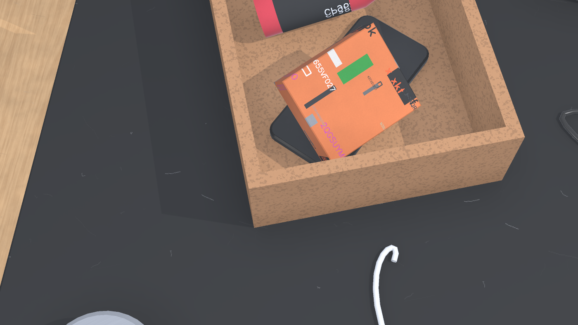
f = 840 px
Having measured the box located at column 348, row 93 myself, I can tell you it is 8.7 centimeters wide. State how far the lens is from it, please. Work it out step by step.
True span = 8.7 cm (your figure)
Edge pixels: (300, 125), (396, 63)
Span in pixels = √((396 - 300)² + (125 - 63)²) = 114 px
Depth = focal length × true span / span in pixels = 840 × 8.7 / 114 = 64.1 cm
